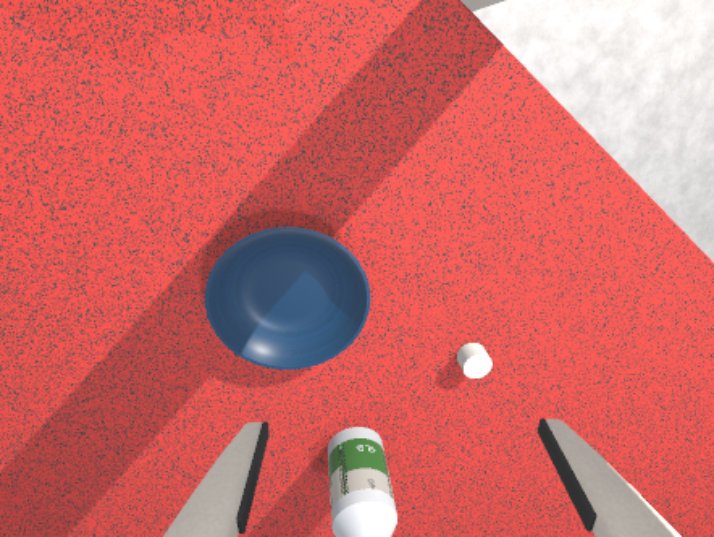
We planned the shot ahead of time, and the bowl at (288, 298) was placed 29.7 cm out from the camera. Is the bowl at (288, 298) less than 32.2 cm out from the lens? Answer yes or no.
yes
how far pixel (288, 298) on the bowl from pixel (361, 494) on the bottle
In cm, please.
15
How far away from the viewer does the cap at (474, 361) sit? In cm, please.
32.5
